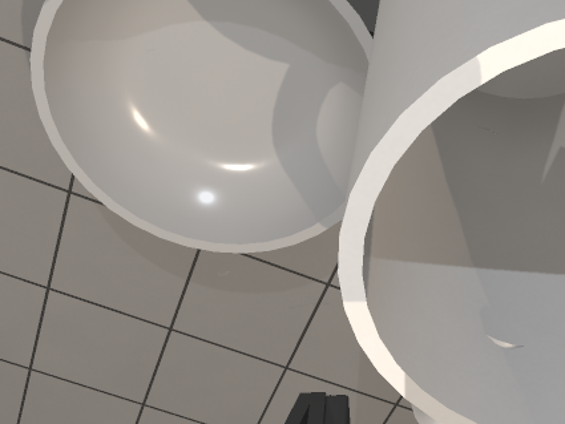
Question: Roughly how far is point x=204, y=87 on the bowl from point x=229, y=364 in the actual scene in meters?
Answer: about 0.105m

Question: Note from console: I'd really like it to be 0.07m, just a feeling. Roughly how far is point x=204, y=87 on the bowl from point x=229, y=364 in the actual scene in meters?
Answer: about 0.105m

